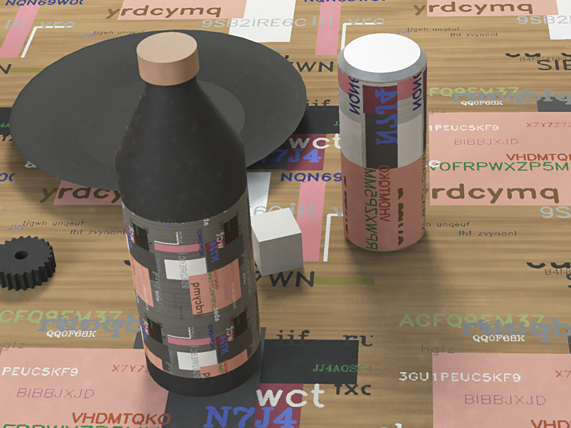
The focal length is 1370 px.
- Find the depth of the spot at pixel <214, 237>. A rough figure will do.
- 72 centimetres
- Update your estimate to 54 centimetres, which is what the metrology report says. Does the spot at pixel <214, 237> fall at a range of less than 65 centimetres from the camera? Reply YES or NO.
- YES
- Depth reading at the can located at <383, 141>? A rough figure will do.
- 62 centimetres
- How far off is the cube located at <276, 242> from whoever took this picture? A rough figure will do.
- 64 centimetres
